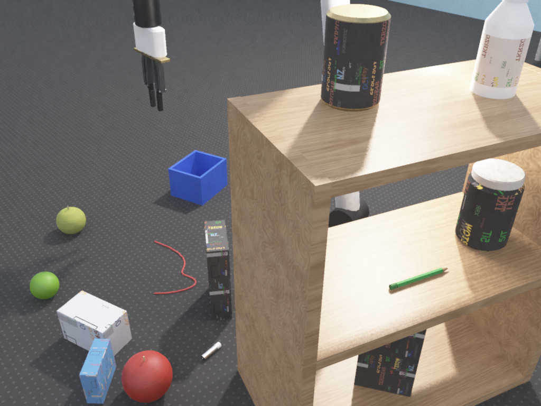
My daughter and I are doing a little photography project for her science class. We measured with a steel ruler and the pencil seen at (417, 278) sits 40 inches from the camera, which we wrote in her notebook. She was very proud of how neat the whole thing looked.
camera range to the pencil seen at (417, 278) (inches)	40
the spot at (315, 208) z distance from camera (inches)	26.8
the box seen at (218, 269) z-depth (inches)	52.5
